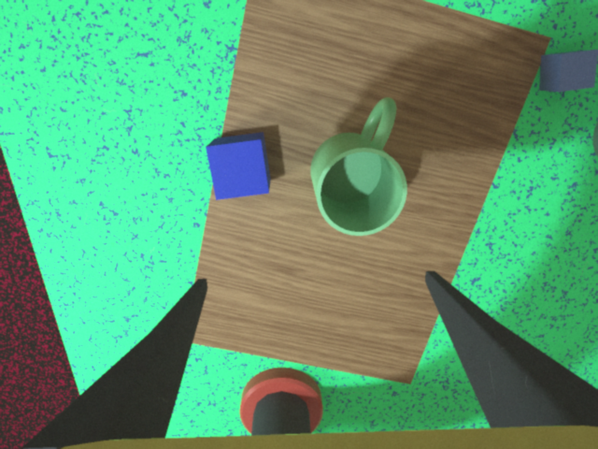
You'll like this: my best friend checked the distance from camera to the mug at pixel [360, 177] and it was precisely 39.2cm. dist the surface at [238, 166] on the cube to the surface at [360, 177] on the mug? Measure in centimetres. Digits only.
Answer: 11.5
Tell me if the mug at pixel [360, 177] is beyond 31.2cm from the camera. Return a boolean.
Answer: true
